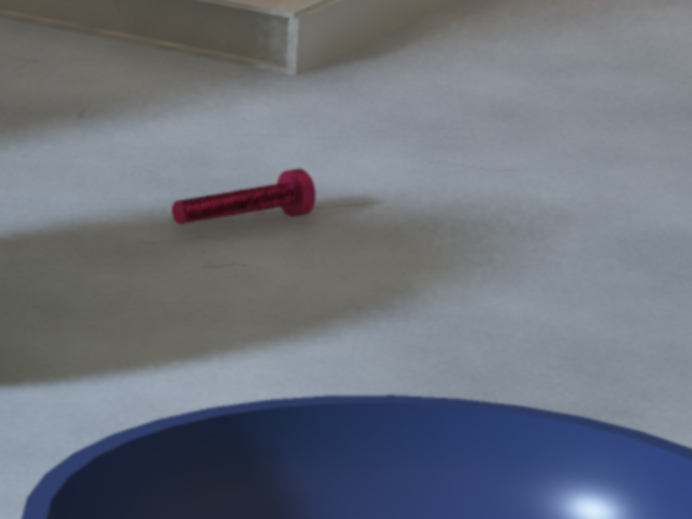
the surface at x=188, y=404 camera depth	0.702 m
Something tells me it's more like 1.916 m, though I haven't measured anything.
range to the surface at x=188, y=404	0.702 m
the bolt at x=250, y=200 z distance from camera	0.782 m
